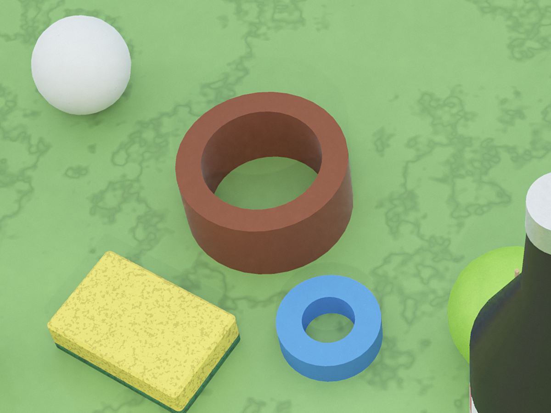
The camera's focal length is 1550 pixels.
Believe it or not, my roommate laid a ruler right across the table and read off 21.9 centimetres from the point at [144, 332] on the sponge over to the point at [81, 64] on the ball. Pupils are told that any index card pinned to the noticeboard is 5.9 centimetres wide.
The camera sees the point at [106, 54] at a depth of 114.2 centimetres.
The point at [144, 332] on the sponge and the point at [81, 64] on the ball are 21.9 centimetres apart.
